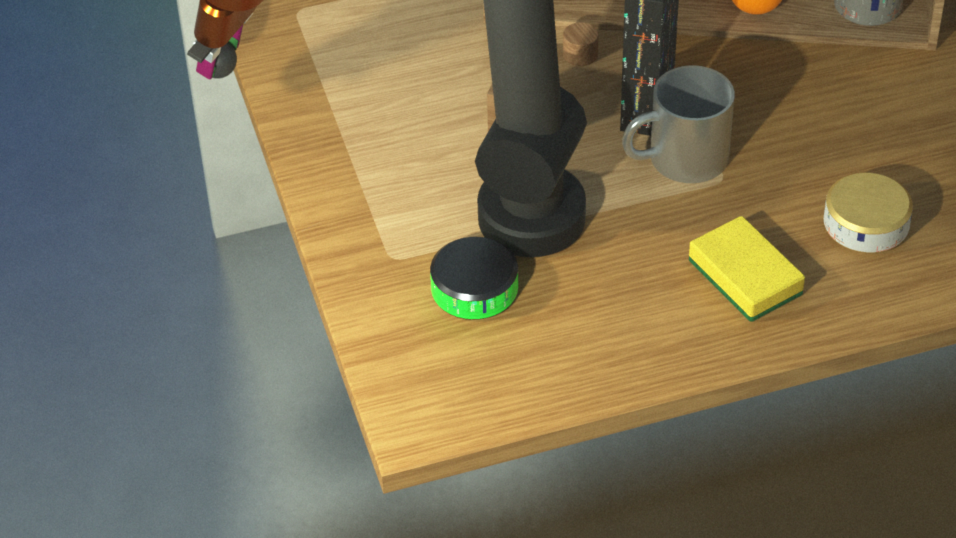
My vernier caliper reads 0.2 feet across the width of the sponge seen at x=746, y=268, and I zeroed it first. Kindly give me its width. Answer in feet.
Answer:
0.2 feet wide.
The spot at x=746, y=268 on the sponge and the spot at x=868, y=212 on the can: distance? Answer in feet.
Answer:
Straight line: 0.4 feet.
